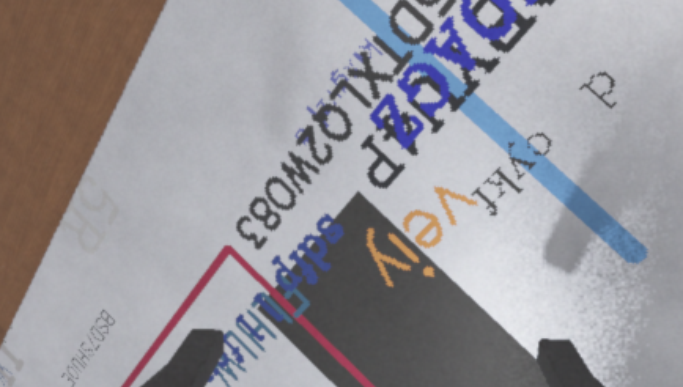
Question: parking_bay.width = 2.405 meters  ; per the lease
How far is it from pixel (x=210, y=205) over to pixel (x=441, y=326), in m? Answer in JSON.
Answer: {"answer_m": 0.091}

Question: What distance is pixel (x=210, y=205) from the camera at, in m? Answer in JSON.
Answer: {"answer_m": 0.191}

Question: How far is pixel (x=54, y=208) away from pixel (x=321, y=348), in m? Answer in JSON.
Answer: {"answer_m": 1.559}

